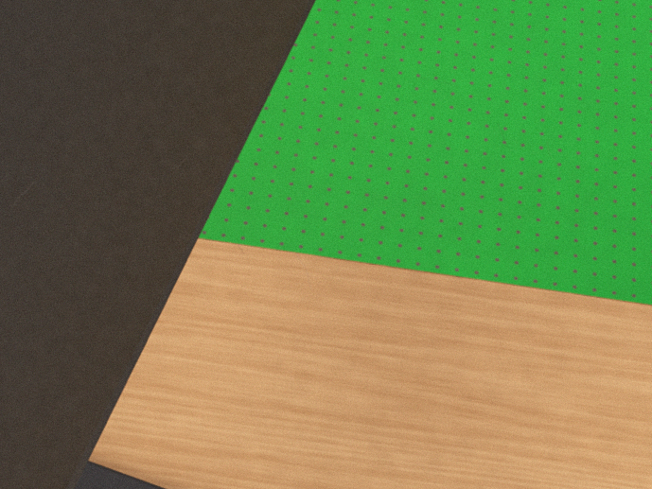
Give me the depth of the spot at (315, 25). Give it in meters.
The spot at (315, 25) sits about 1.715 metres away.
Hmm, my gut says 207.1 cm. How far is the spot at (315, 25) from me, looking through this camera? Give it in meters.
Around 1.715 metres.
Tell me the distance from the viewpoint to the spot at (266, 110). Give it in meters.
Its depth is about 1.639 metres.
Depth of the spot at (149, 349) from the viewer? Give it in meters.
0.603 metres or so.
